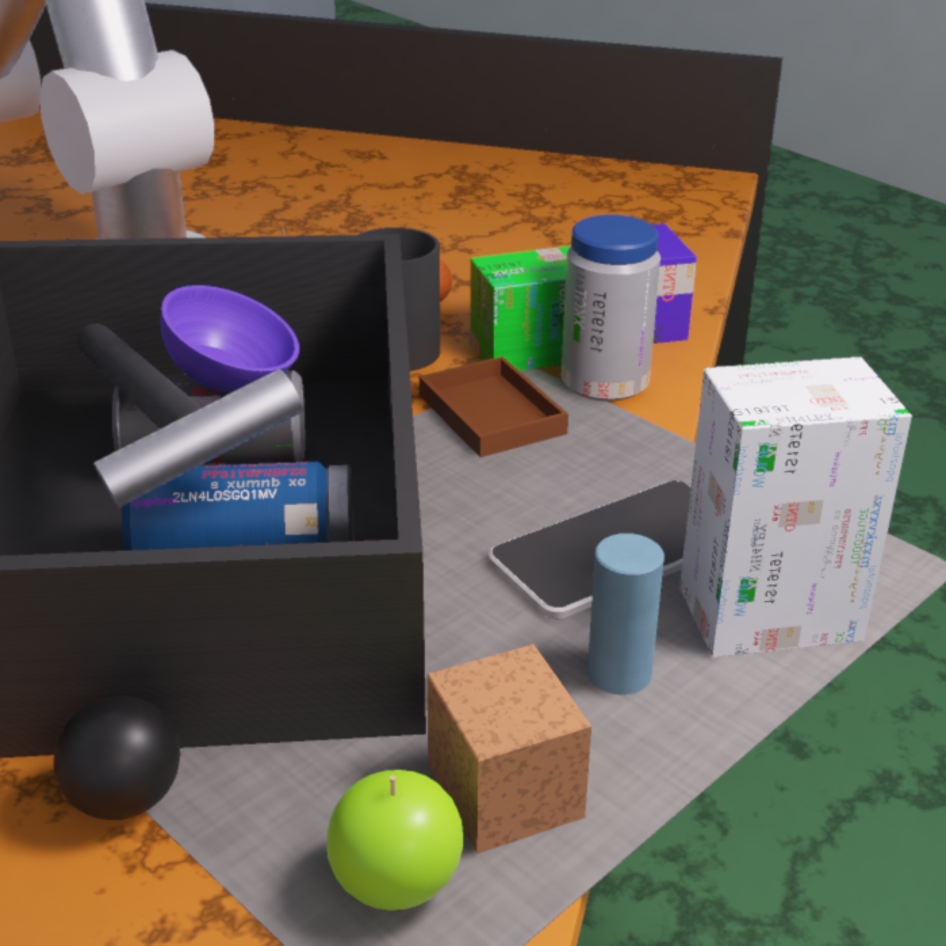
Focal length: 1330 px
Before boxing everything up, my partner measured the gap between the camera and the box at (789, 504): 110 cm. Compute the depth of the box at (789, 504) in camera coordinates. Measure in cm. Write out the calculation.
Depth = 110.0 cm, as given
So the depth is 110.0 cm.
